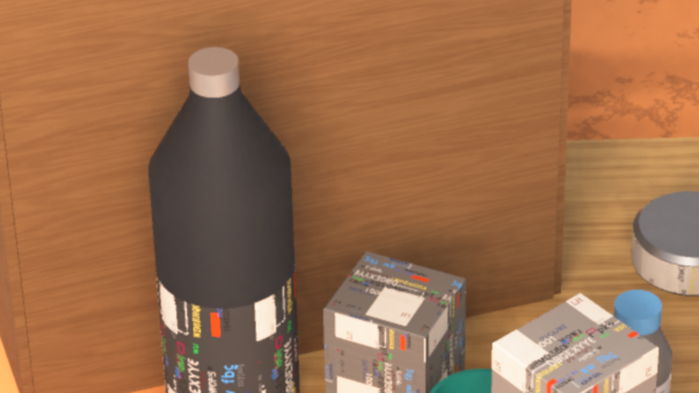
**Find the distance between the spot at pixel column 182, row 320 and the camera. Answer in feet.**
The depth at the spot at pixel column 182, row 320 is 5.8 feet.

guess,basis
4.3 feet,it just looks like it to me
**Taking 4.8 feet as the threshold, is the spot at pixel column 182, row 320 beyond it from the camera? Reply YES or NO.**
YES.

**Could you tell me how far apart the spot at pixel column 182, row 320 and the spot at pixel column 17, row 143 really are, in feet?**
The distance from the spot at pixel column 182, row 320 to the spot at pixel column 17, row 143 is 0.5 feet.

